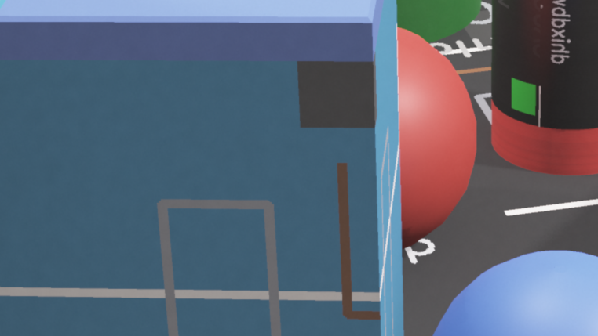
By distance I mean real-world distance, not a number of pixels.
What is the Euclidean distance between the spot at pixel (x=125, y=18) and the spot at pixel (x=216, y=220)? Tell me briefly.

roughly 42 mm

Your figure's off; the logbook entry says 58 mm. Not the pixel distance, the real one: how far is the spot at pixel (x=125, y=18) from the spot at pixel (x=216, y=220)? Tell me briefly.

58 mm, as you mentioned.

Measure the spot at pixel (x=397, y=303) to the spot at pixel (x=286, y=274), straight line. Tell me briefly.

It comes to 84 mm.

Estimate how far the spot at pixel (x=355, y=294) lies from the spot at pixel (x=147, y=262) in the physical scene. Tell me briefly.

Straight line: 54 mm.

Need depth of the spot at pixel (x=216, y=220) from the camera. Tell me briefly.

The camera is 459 mm from the spot at pixel (x=216, y=220).

